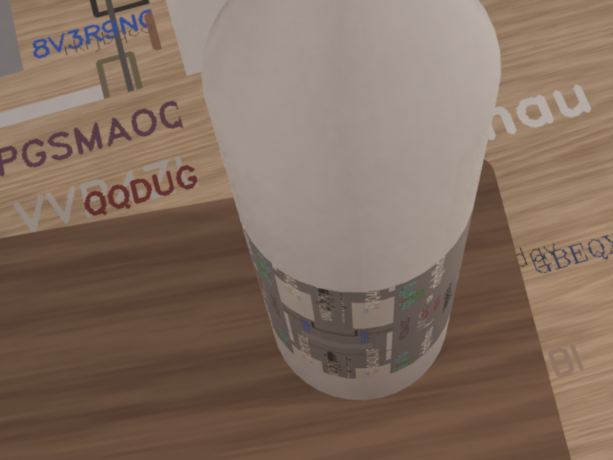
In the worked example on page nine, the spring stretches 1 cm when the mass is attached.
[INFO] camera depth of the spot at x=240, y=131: 28.8 cm
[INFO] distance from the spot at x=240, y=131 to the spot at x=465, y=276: 25.8 cm
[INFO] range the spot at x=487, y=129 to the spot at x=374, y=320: 10.8 cm
